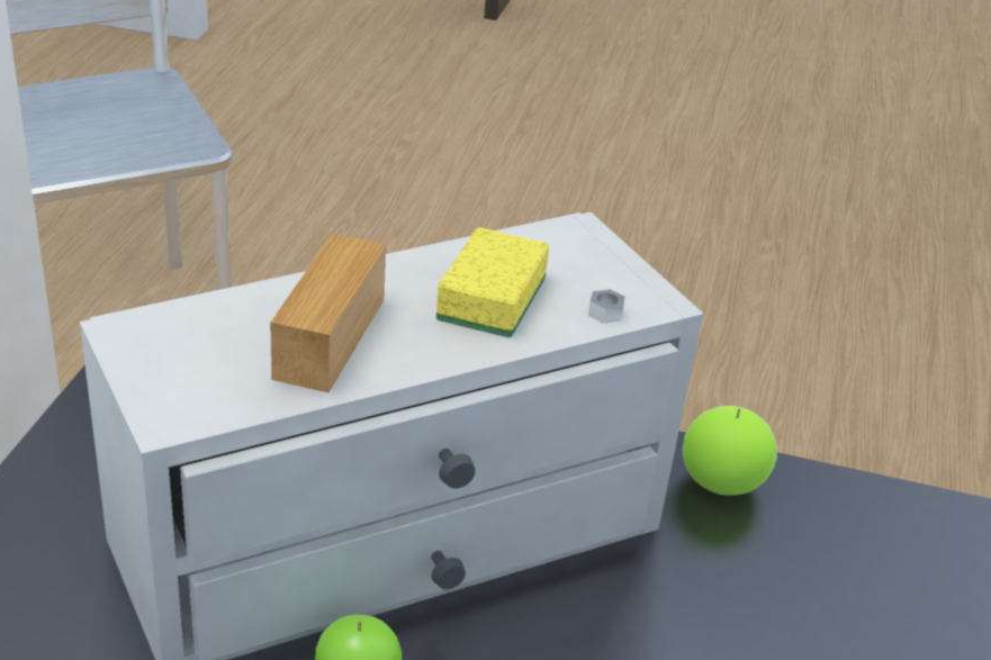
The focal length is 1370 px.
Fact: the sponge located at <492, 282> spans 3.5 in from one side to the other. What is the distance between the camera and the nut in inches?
52.9

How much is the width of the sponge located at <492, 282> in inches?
3.5

